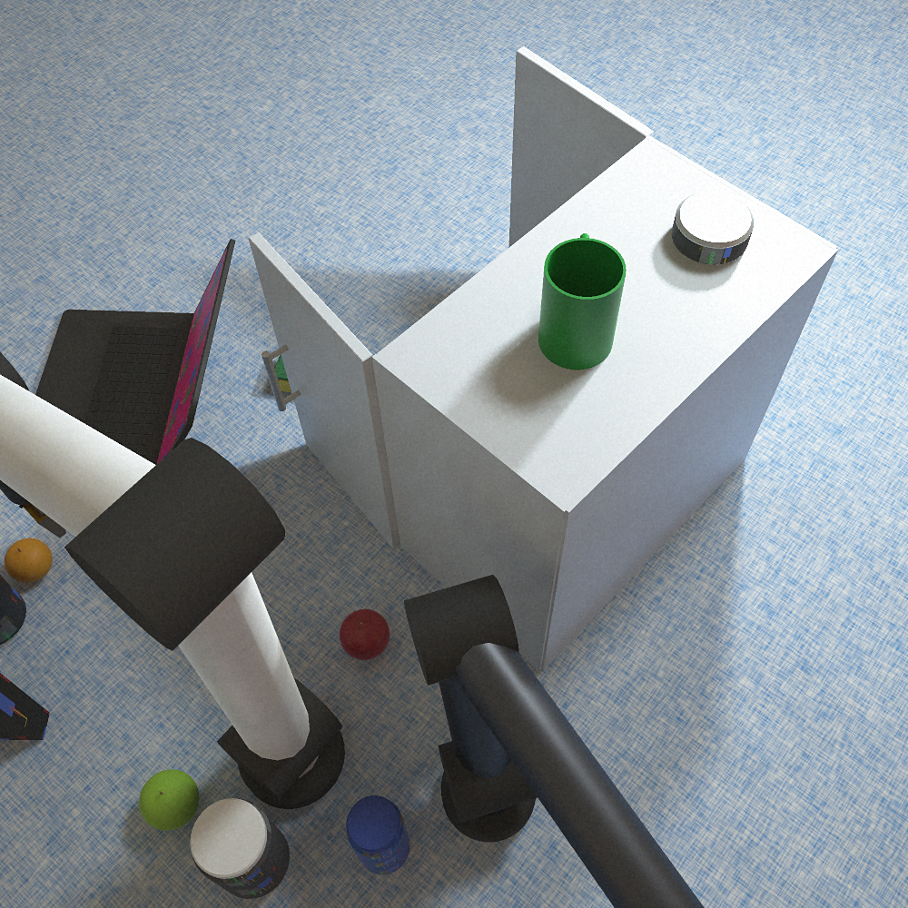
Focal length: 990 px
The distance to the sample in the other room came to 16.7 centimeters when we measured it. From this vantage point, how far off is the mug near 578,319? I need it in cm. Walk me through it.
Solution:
True span ≈ 13.1 cm
Endpoints: (566, 367), (590, 238)
Apparent span = √((590 - 566)² + (367 - 238)²) = 131 px
Depth = focal length · true span / apparent span = 990 · 13.1 / 131 = 99.0 cm
